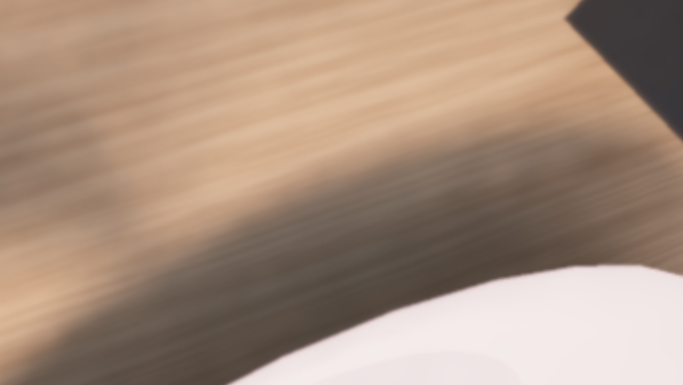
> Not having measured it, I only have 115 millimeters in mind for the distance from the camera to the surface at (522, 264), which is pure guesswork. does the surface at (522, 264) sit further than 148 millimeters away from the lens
Yes.
